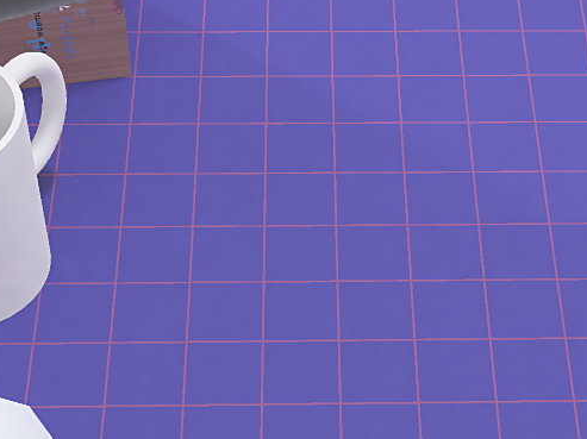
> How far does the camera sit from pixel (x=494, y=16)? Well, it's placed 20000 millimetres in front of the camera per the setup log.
20000 millimetres can't be right. It looks like about 813 millimetres.
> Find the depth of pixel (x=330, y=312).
About 693 millimetres
